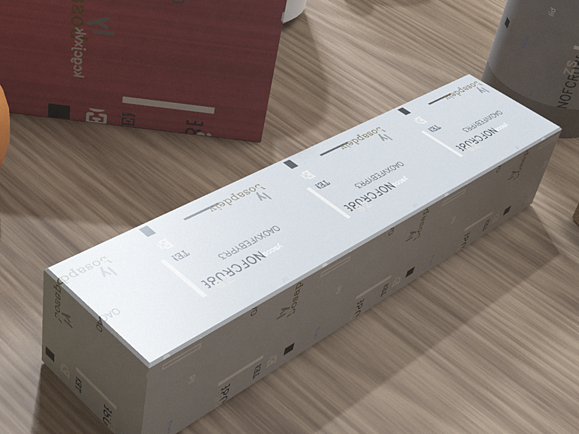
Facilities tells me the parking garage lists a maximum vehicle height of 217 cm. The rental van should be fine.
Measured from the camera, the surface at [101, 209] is 34 cm away.
